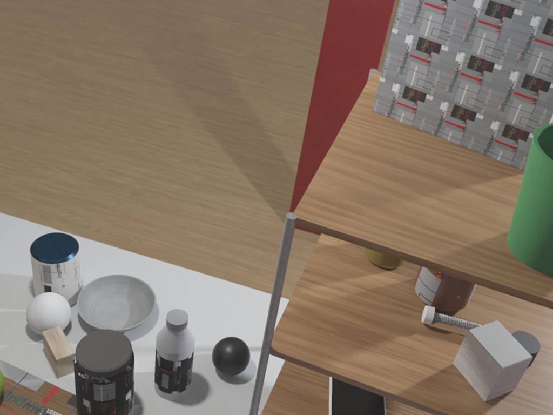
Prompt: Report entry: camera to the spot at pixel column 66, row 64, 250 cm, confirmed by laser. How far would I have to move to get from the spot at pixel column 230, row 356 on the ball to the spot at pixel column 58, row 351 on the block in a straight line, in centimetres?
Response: 20.4 cm

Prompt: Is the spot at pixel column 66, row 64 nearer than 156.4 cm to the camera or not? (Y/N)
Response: N

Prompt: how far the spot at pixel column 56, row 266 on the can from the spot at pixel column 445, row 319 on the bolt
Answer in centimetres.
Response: 49.7 cm

